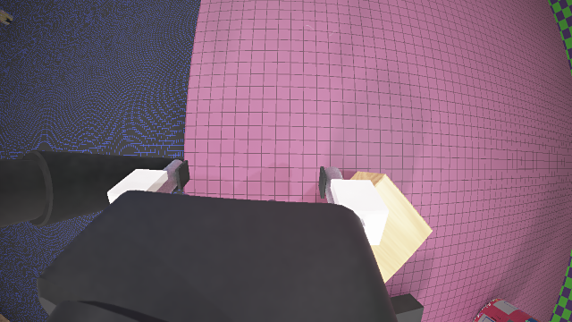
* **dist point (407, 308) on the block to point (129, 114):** 105cm
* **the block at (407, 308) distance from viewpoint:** 18cm
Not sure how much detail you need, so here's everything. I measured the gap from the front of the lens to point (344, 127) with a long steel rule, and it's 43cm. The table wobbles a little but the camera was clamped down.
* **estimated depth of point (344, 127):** 43cm
